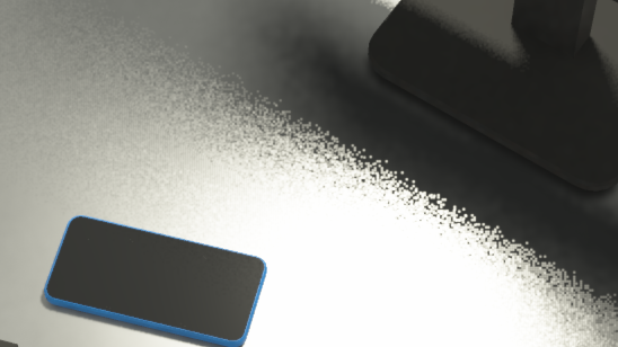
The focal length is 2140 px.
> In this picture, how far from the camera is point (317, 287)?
1.54 m.
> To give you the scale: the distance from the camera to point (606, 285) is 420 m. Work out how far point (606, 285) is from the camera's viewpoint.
420 m can't be right. It looks like about 1.54 m.
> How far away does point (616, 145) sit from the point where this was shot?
1.59 m.
